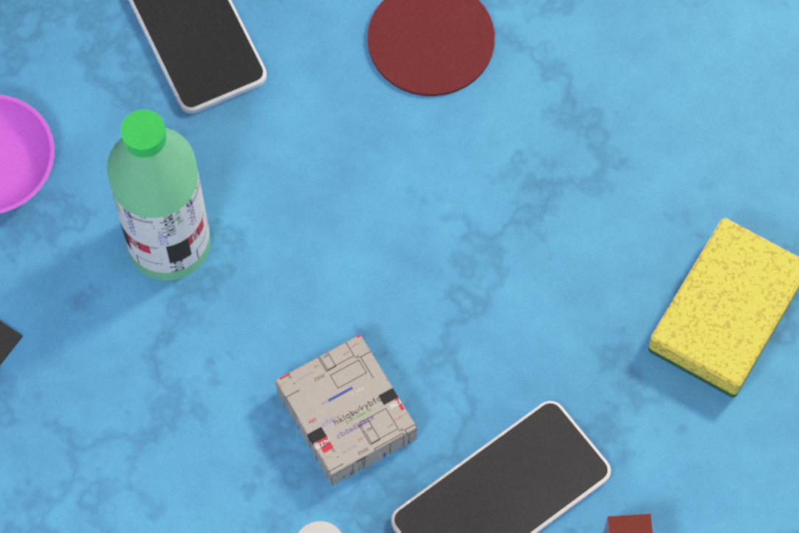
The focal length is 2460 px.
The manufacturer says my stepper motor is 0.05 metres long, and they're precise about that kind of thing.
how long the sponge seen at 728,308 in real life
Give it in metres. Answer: 0.12 metres.
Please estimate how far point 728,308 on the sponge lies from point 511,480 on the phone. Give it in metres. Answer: 0.2 metres.
